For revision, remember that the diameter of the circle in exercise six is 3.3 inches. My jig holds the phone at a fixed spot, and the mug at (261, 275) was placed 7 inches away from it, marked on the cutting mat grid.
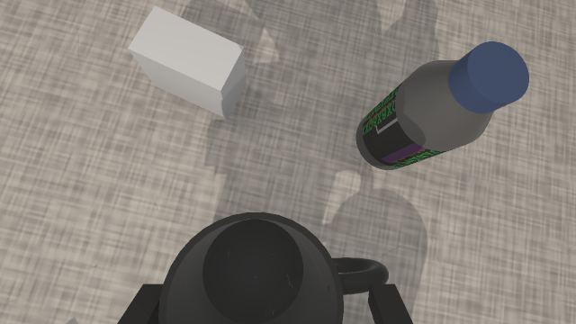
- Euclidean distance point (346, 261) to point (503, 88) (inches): 4.2
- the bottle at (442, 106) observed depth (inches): 4.9
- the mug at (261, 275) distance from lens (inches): 7
